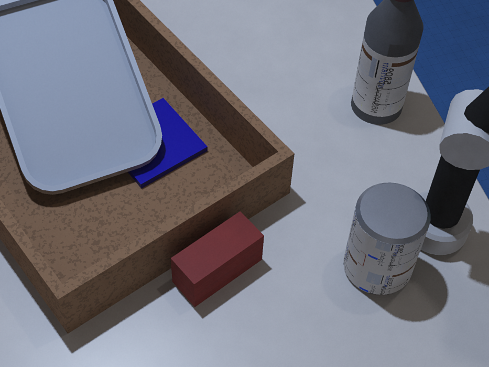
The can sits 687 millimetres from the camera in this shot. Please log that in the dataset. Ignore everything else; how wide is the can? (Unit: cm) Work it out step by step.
Depth ≈ 68.7 cm (given)
Endpoints: (350, 227), (420, 250)
Size in pixels = √((420 − 350)² + (250 − 227)²) = 74 px
Focal length ≈ 900 px
True size = depth × size in pixels ÷ focal length = 68.7 × 74 ÷ 900 = 5.6 cm
